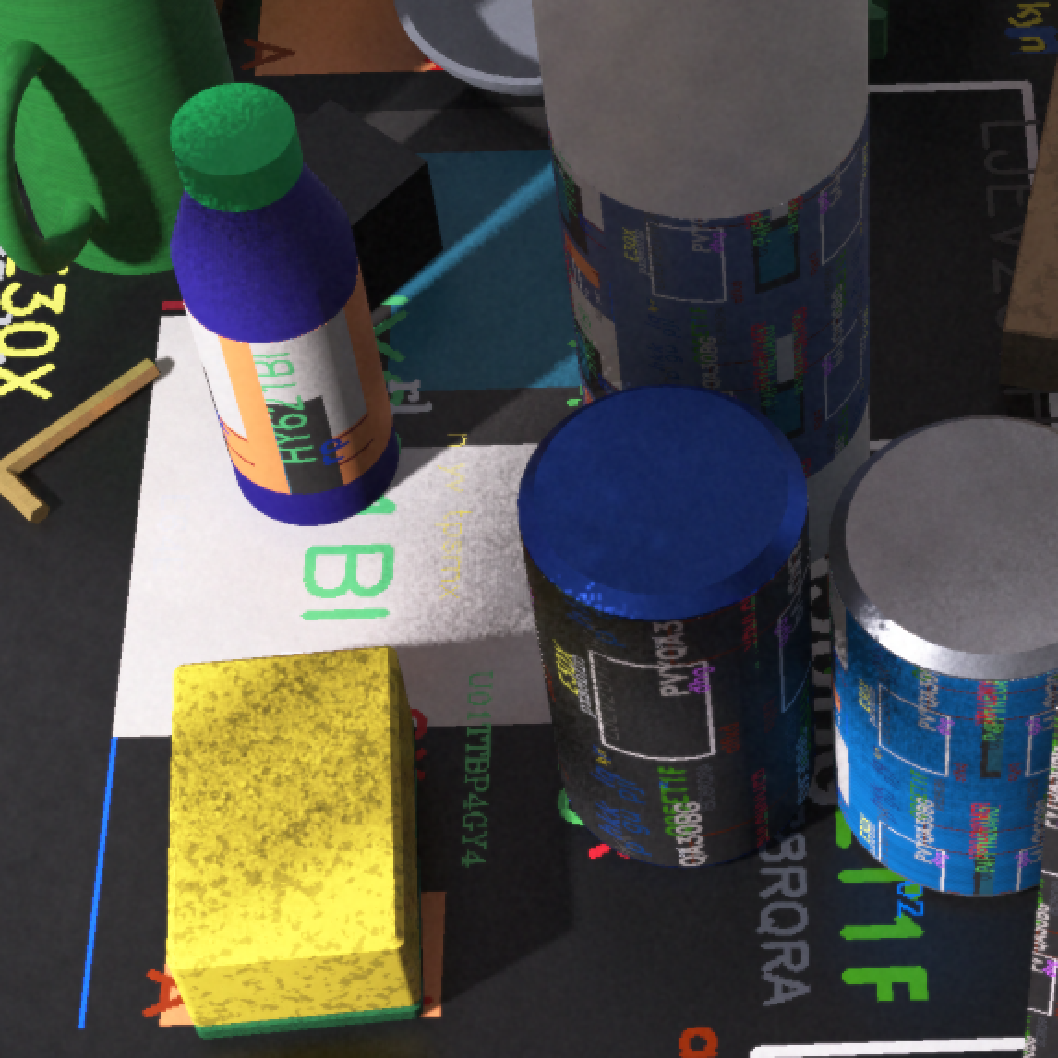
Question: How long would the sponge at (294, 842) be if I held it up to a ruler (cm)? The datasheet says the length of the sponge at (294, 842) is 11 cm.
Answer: 11

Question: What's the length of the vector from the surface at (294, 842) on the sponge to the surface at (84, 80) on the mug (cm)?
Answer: 26.9

